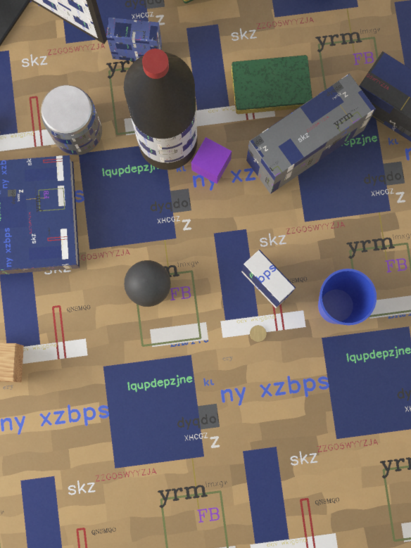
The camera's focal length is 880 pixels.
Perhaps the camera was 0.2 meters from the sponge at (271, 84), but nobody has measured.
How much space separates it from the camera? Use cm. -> ~130.3 centimetres
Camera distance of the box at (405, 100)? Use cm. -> ~124.6 centimetres
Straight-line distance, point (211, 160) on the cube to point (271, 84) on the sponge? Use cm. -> ~15.2 centimetres
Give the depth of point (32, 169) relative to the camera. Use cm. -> ~127.6 centimetres
